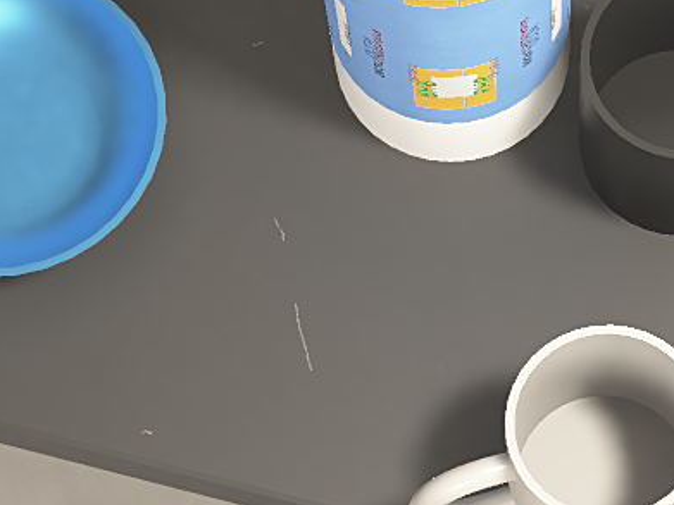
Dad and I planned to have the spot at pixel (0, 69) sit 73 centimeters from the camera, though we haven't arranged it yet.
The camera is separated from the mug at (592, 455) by 118.2 centimeters.
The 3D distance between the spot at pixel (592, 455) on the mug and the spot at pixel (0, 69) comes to 26.6 centimeters.
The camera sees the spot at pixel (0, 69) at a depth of 124.3 centimeters.
